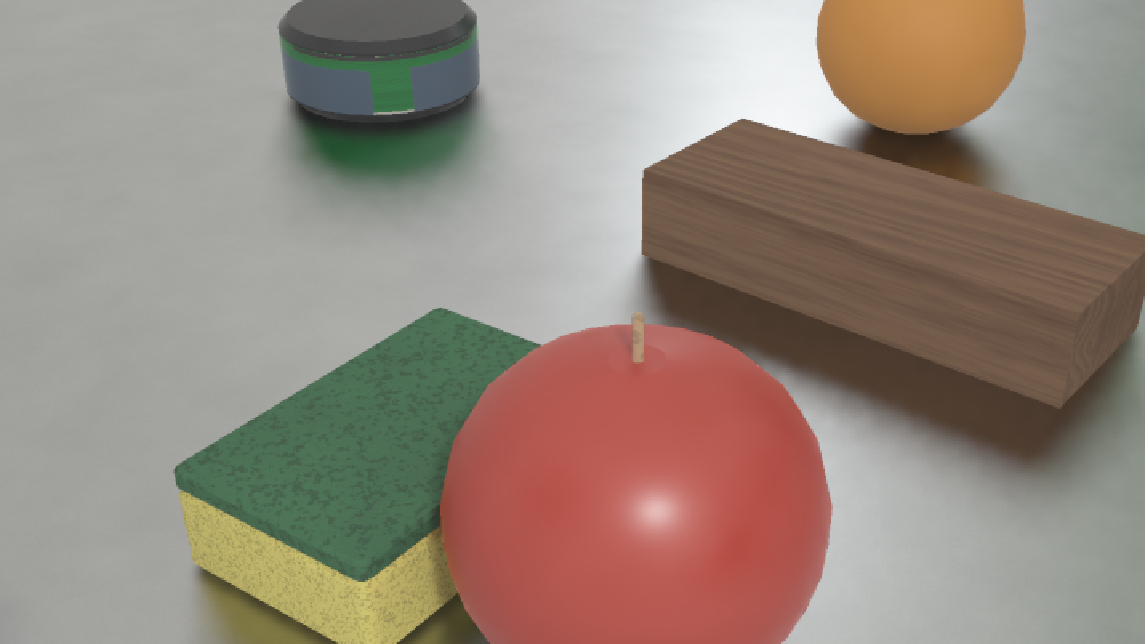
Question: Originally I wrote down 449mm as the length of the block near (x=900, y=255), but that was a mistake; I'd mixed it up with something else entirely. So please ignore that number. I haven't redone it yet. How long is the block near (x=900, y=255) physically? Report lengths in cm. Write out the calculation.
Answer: Distance from the camera ≈ 45.5 cm
Endpoints: (642, 187), (1134, 331)
Size in pixels = √((1134 - 642)² + (331 - 187)²) = 513 px
Focal length ≈ 1390 px
Actual size = distance from the camera × size in pixels / focal length = 45.5 × 513 / 1390 = 16.8 cm
